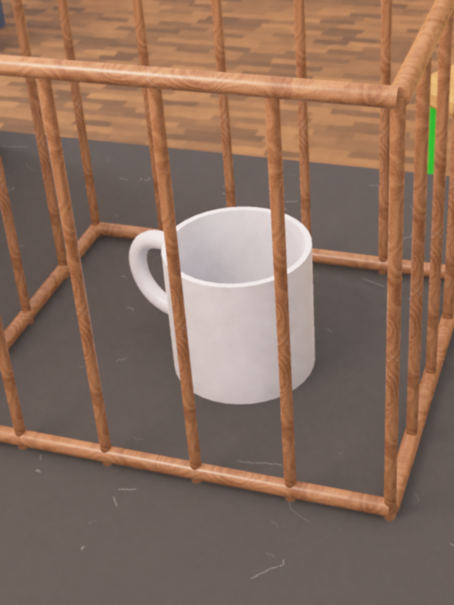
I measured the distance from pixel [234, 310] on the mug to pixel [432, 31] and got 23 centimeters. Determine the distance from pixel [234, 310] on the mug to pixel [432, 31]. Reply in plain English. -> The vector from pixel [234, 310] on the mug to pixel [432, 31] has a length of 23 centimeters.
